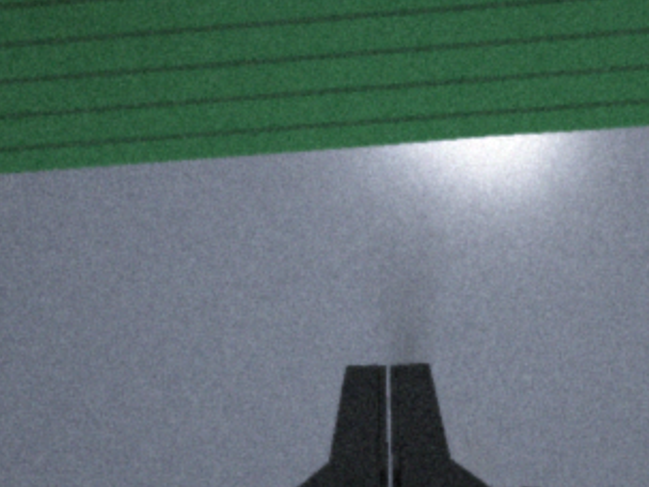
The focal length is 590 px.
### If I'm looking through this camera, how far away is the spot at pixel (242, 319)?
1.566 meters

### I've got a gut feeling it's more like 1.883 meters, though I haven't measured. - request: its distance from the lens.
1.566 meters

